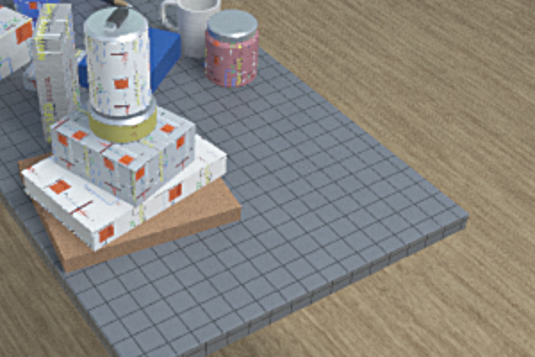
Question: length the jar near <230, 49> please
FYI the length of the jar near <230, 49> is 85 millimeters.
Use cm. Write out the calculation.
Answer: Actual span = 8.5 cm (your figure)
Answer: 8.5 cm
